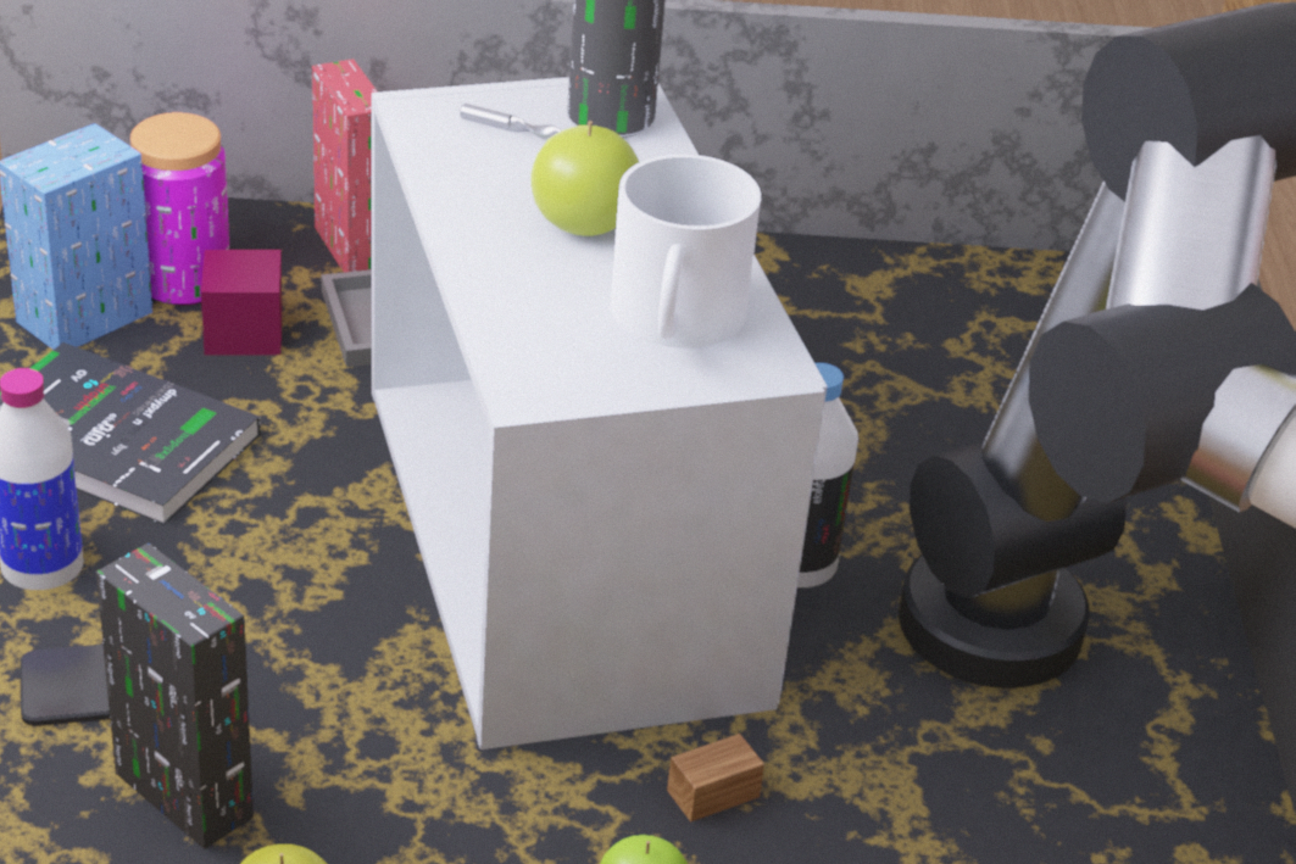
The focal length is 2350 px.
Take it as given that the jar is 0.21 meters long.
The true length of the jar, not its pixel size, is 0.21 meters.
